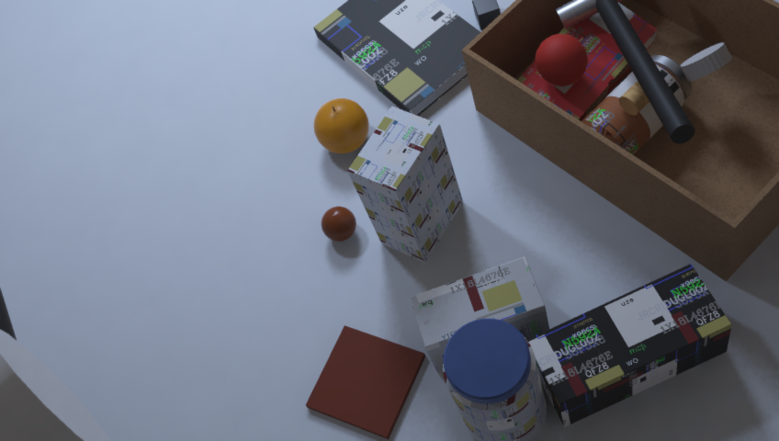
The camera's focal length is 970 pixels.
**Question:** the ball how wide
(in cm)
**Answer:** 4.1 centimeters.

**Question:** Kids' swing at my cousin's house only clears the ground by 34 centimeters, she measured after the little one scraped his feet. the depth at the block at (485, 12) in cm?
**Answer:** 128.8 centimeters.

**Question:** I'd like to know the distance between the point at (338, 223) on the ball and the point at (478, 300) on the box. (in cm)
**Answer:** 21.8 centimeters.

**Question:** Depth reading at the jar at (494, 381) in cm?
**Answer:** 90 centimeters.

